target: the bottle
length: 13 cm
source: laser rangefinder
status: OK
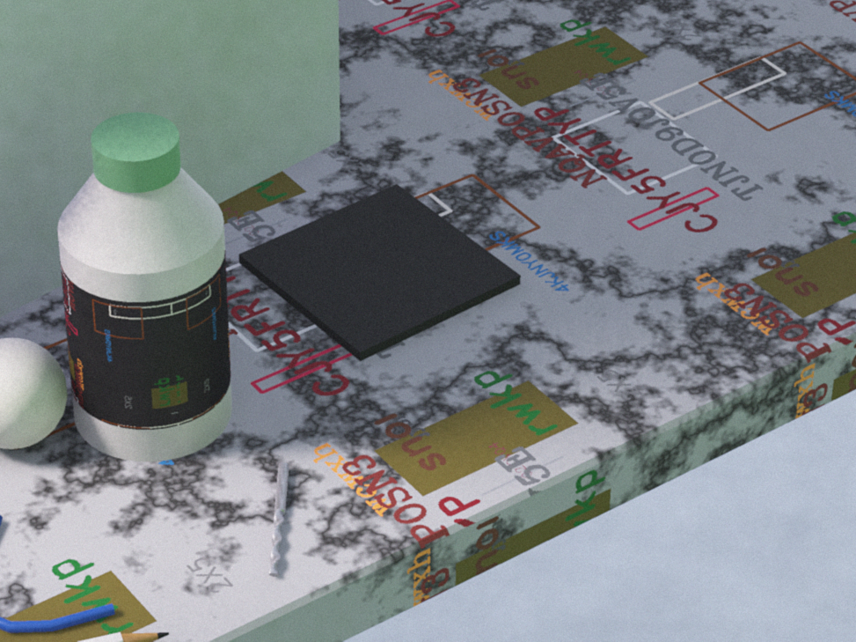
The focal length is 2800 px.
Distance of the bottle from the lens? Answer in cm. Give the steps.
True size = 13.0 cm (as stated)
Endpoints: (131, 112), (159, 461)
Apparent size = sqrt((159 - 131)^2 + (461 - 112)^2) = 350 px
Depth = focal length * true size / apparent size = 2800 * 13.0 / 350 = 104.0 cm
